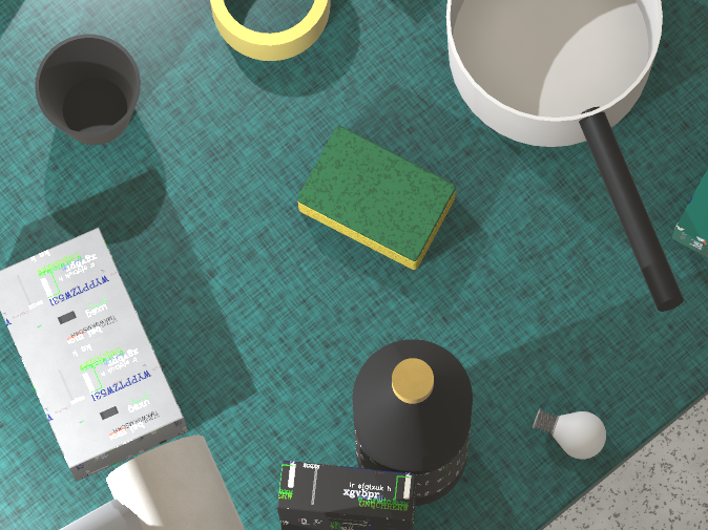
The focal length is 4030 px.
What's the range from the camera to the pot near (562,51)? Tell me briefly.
Roughly 3.25 m.

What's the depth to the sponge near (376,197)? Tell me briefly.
It's about 3.18 m away.

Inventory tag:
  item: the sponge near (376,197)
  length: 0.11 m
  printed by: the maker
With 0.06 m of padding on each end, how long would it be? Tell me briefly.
That would be 0.23 m.

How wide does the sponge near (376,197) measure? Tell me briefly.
0.07 m wide.

